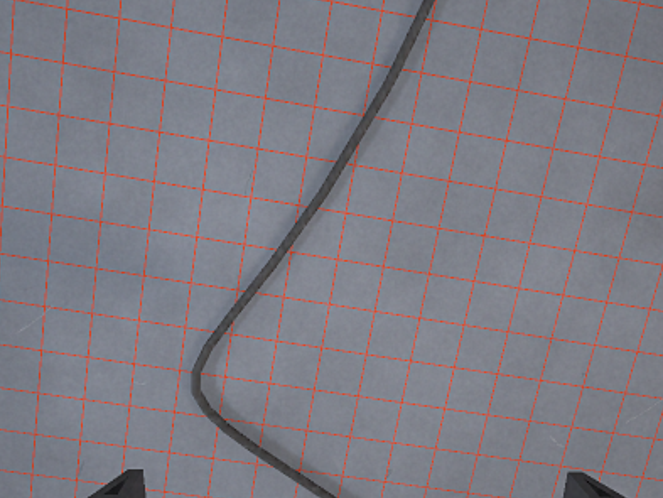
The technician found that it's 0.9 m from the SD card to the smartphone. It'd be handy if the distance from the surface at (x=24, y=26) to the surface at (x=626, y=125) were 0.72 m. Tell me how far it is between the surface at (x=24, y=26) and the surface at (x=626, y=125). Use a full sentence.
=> Between the surface at (x=24, y=26) and the surface at (x=626, y=125), the distance is 0.2 m.
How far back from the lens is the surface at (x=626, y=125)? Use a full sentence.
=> Seen from the camera, the surface at (x=626, y=125) lies at a depth of 0.18 m.
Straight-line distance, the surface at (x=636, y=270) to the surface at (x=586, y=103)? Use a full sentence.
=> The straight-line distance between the surface at (x=636, y=270) and the surface at (x=586, y=103) is 0.06 m.
